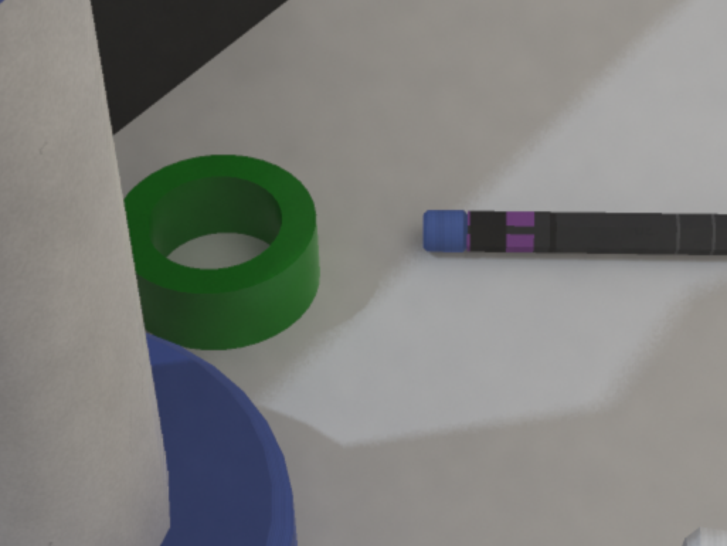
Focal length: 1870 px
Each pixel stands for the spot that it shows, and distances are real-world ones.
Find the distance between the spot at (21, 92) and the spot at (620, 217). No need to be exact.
about 22 cm
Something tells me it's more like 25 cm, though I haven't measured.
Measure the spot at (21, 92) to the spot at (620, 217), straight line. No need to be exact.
about 22 cm
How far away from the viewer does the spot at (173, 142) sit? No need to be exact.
about 49 cm
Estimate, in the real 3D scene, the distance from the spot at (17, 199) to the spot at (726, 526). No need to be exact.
about 19 cm
